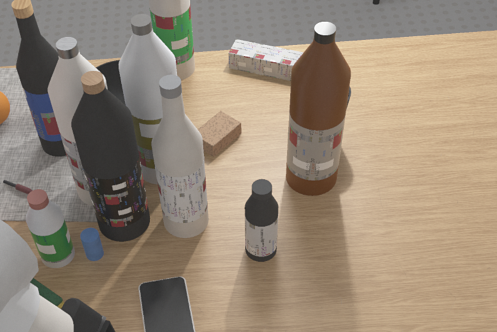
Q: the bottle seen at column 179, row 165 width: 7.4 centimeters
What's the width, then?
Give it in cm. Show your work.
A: Real size = 7.4 cm, as given
No estimate is needed, so the answer is 7.4 cm.
